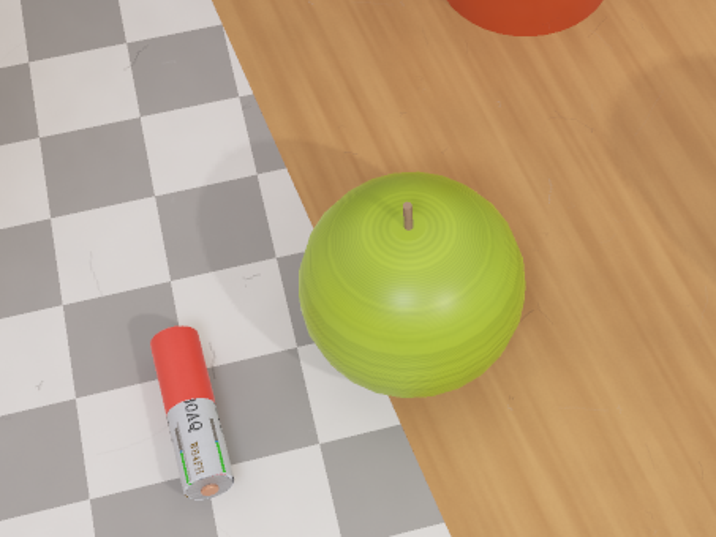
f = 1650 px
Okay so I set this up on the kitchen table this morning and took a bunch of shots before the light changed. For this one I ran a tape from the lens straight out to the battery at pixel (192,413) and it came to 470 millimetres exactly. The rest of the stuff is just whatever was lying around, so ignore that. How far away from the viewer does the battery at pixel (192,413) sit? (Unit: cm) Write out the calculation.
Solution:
Depth = 47.0 cm (your figure)
No estimate is needed, so the answer is 47.0 cm.
